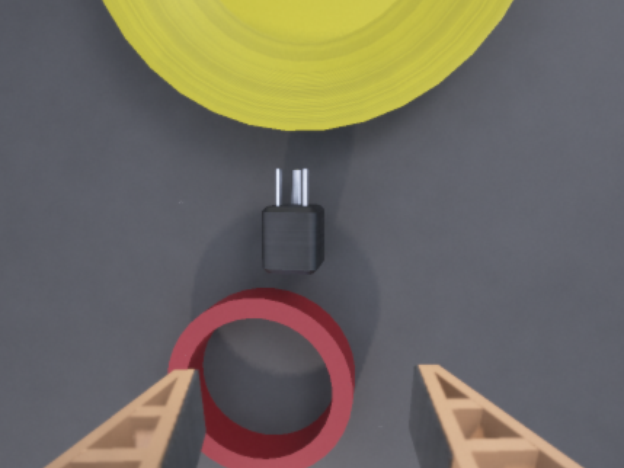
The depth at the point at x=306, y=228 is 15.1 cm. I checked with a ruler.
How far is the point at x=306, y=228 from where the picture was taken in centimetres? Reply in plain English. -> I'll go with the given 15.1 cm.
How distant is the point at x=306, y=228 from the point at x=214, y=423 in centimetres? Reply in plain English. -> I get 8.9 cm.
